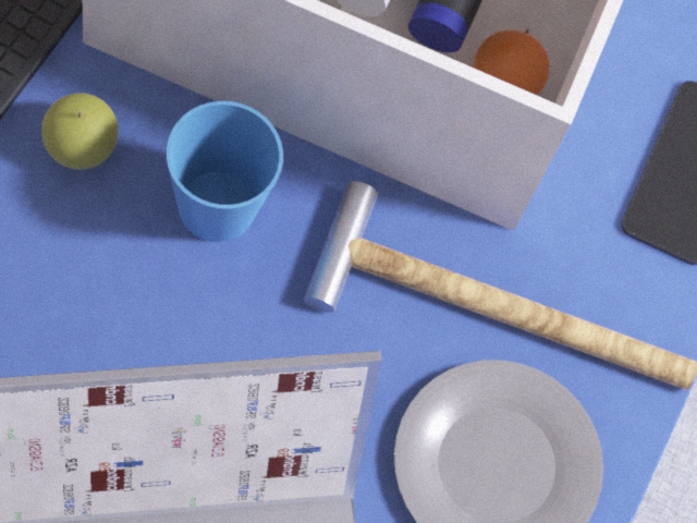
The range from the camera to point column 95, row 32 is 1.7 meters.
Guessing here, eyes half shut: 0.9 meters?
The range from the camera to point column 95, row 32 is 1.7 meters.
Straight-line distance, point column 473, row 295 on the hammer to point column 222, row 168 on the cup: 0.2 meters.
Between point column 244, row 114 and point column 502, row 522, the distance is 0.4 meters.
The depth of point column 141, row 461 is 1.5 meters.
